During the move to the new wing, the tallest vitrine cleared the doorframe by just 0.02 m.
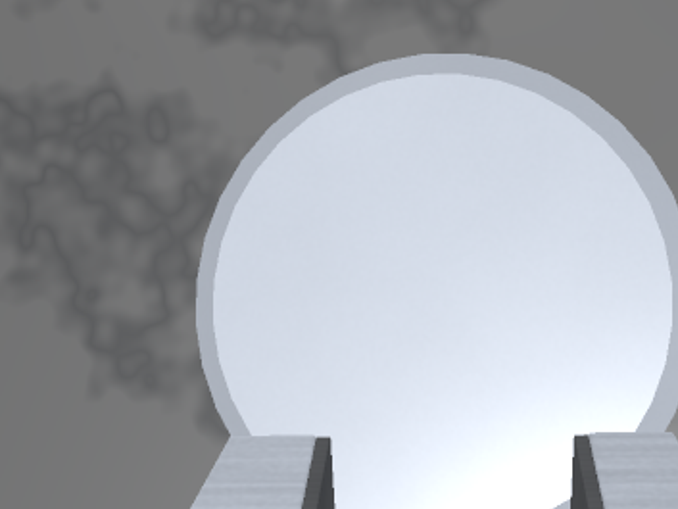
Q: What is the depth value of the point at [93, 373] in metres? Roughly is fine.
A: 0.28
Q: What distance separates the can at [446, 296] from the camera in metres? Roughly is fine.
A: 0.15
